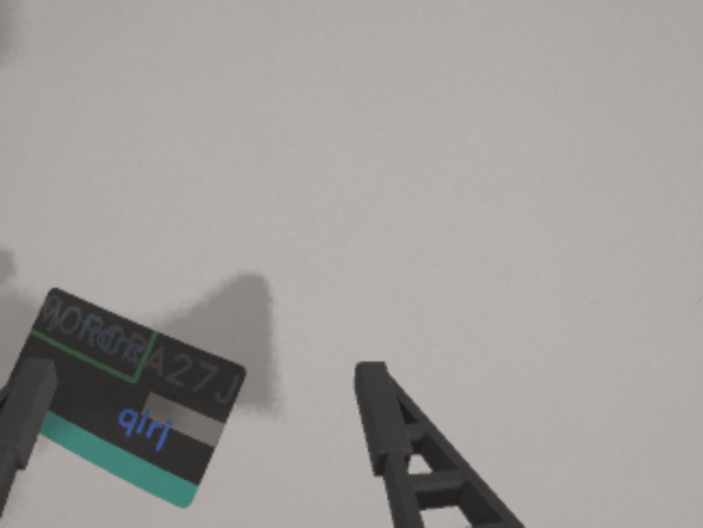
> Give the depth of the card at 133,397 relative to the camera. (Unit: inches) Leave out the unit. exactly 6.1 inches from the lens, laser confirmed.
6.1
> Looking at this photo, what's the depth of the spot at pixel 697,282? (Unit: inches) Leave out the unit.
6
